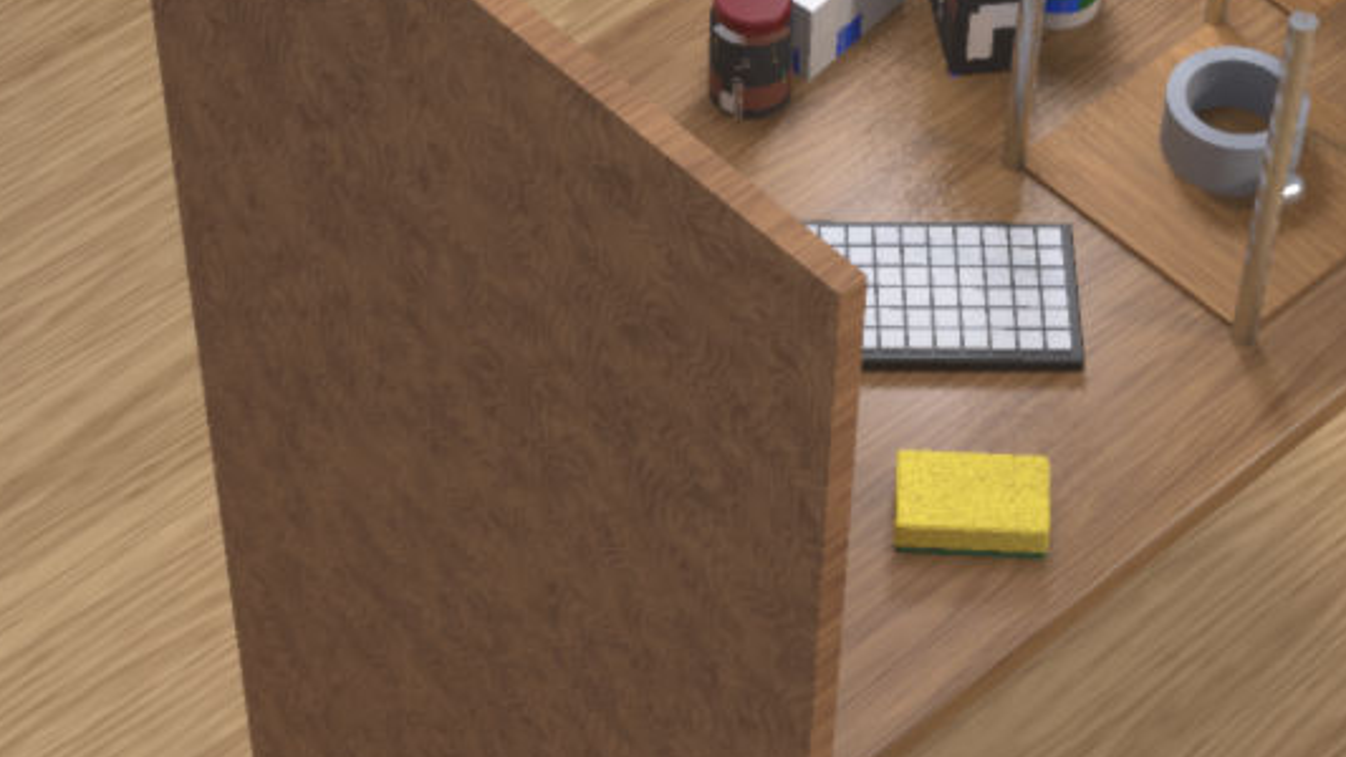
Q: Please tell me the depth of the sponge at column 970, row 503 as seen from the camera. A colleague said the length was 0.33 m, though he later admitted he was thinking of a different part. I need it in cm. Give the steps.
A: Real size ≈ 10.2 cm
Edge pixels: (894, 500), (1050, 507)
Size in pixels = √((1050 − 894)² + (507 − 500)²) = 156 px
Focal length ≈ 3660 px
Distance from the camera = focal length × real size ÷ size in pixels = 3660 × 10.2 ÷ 156 = 239.3 cm
